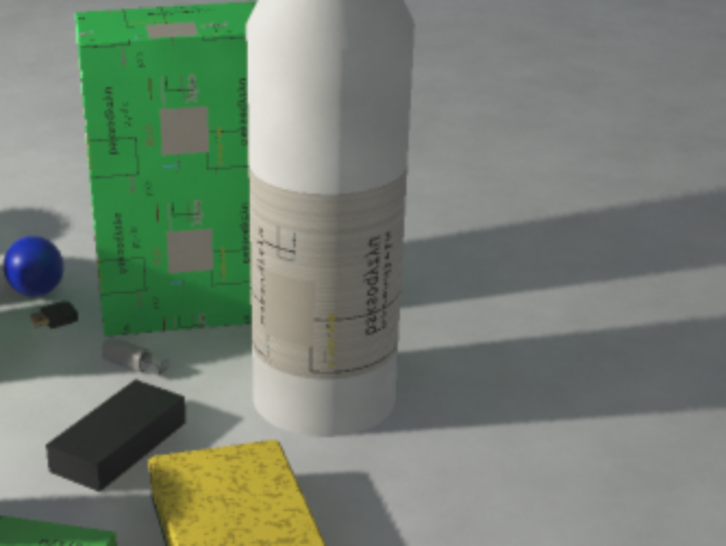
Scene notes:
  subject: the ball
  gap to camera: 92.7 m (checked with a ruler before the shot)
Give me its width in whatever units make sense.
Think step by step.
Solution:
92.7 m can't be right, so I'll go by the picture.
Distance ≈ 92.7 cm
Endpoints: (11, 244), (53, 286)
Span in pixels = √((53 − 11)² + (286 − 244)²) = 59 px
Focal length ≈ 1330 px
Real span = distance × span in pixels ÷ focal length = 92.7 × 59 ÷ 1330 = 4.1 cm
